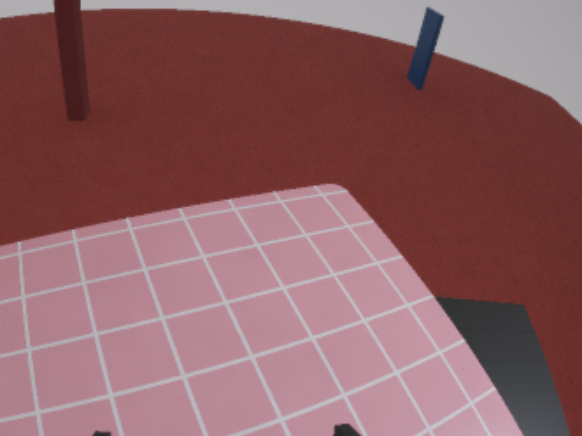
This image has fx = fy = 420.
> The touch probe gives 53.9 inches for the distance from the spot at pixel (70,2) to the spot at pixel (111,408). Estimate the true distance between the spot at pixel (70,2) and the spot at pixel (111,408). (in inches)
I'll go with the given 53.9 inches.
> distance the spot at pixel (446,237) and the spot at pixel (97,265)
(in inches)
It comes to 48.5 inches.
